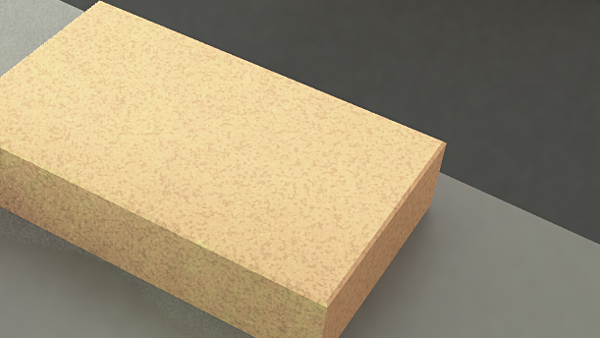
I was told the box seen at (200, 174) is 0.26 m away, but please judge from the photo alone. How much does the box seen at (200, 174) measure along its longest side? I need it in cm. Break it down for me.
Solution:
Depth ≈ 26.2 cm
Edges: (13, 67), (391, 261)
Size in pixels = √((391 - 13)² + (261 - 67)²) = 425 px
Focal length ≈ 1060 px
Actual size = depth × size in pixels / focal length = 26.2 × 425 / 1060 = 10.5 cm
